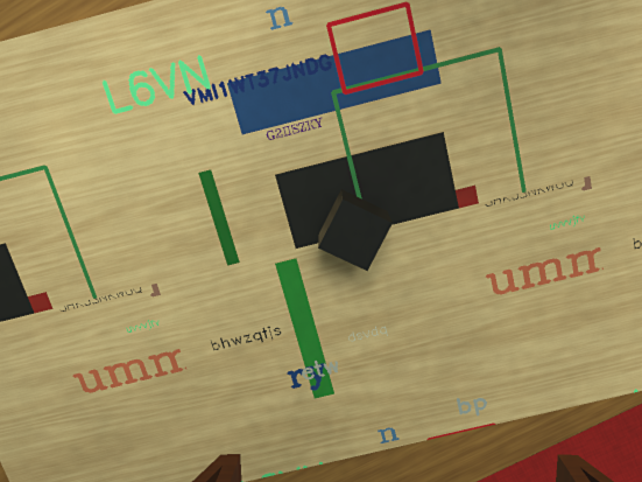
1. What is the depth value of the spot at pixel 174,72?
0.366 metres
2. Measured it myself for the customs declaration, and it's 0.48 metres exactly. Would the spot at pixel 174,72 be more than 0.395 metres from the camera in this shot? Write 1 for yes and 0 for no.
1
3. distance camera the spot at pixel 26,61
0.479 metres
